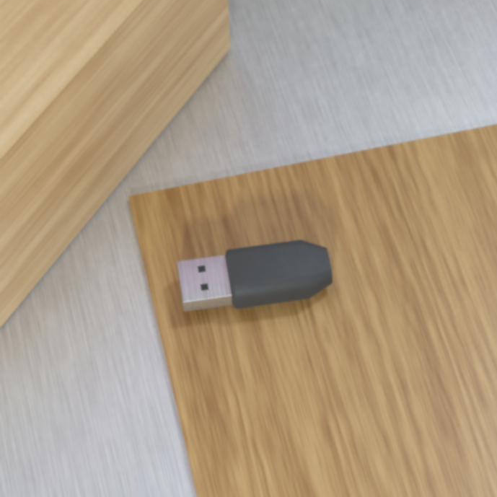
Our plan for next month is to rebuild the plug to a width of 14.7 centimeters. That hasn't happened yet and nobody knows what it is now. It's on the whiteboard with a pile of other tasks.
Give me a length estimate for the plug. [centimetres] 3.6
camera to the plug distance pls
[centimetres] 35.2
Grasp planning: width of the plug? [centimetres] 1.5
